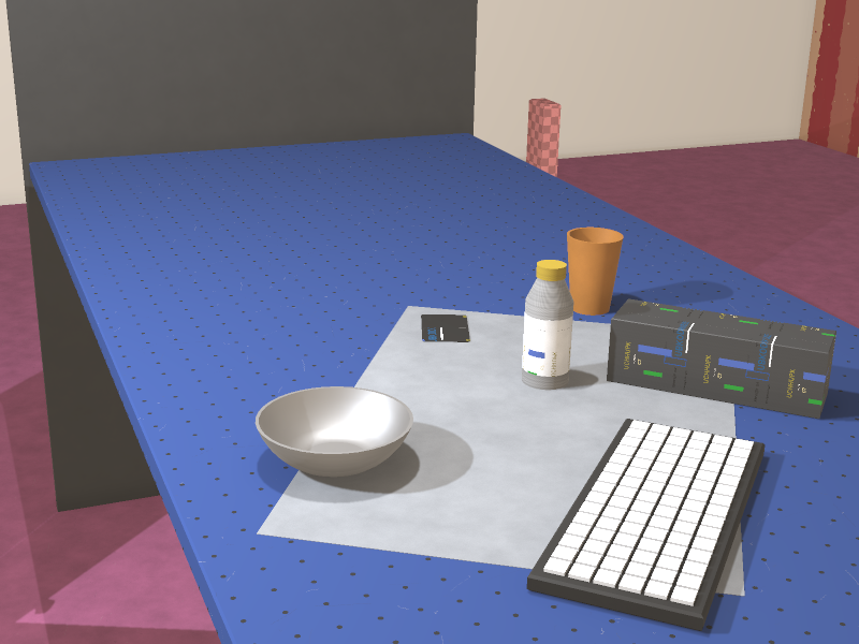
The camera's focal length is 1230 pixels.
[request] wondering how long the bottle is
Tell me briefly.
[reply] The true length of the bottle, not its pixel size, is 133 millimetres.
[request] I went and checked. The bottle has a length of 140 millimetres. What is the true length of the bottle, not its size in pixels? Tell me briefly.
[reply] The true length of the bottle, not its pixel size, is 140 millimetres.
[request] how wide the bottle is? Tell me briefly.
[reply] Measured across, the bottle comes to 50 millimetres.
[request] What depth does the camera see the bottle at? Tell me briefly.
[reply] The distance from the camera to the bottle is 1305 millimetres.
